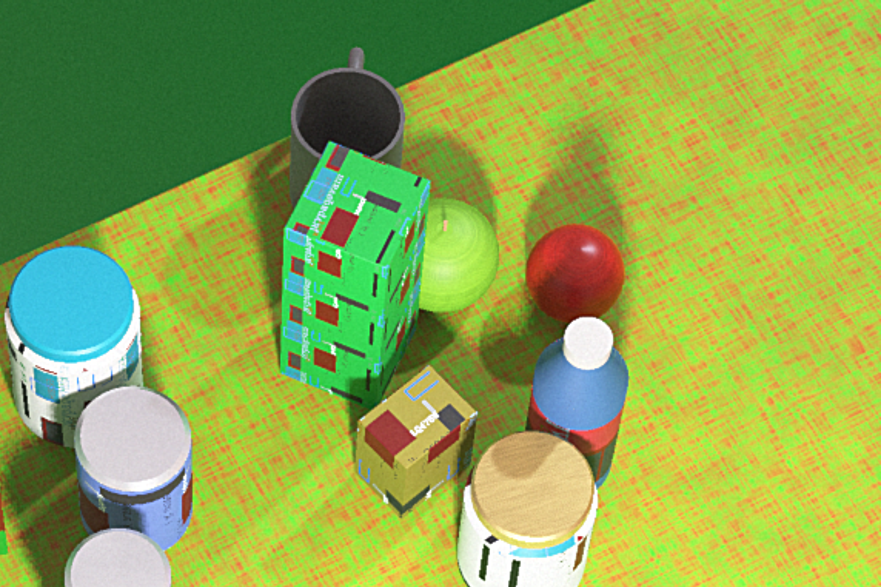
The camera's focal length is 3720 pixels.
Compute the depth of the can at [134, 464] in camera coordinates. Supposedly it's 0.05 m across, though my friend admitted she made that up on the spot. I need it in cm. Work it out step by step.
Actual size ≈ 7.2 cm
Edges: (77, 469), (191, 469)
Apparent size = 191 - 77 = 114 px
Distance from the camera = focal length * actual size / apparent size = 3720 * 7.2 / 114 = 234.9 cm
